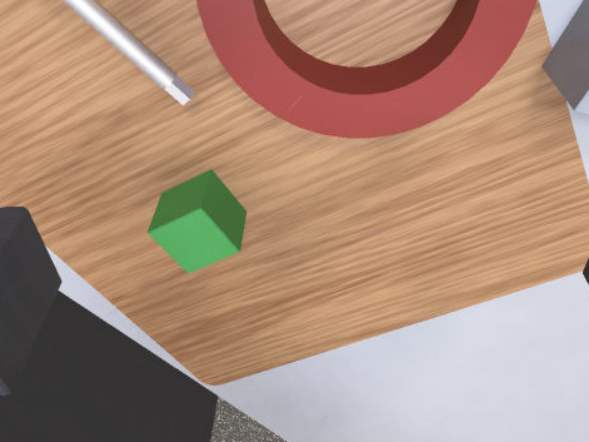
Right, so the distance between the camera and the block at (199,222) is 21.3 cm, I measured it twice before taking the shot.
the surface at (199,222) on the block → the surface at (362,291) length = 10.1 cm
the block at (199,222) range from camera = 21.3 cm
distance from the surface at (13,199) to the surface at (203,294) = 9.8 cm
